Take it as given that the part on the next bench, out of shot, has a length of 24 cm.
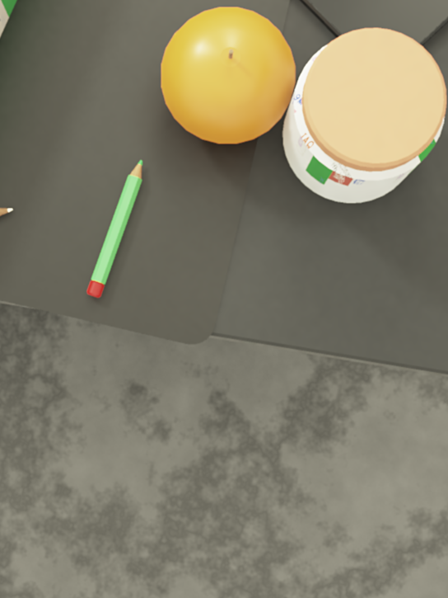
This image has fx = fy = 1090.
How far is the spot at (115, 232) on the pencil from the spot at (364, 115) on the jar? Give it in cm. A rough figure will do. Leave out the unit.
17
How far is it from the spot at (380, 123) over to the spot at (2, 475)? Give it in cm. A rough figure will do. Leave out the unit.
85
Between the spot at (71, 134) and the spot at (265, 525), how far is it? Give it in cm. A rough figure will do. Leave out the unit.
75
